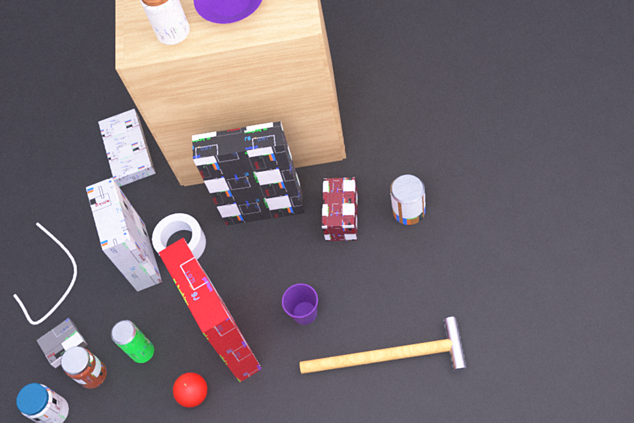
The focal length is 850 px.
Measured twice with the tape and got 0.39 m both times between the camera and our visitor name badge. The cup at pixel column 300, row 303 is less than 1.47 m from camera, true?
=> no
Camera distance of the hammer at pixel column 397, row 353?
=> Estimated at 1.76 m.
